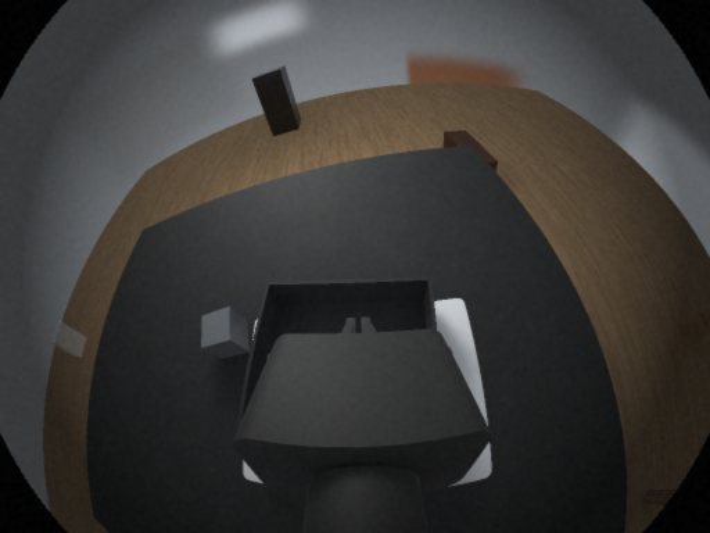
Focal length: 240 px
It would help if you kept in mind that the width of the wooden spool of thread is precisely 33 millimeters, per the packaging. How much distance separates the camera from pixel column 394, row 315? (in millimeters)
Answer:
About 324 millimeters
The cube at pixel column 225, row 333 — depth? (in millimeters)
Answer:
About 291 millimeters
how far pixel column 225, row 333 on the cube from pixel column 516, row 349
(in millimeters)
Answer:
About 395 millimeters
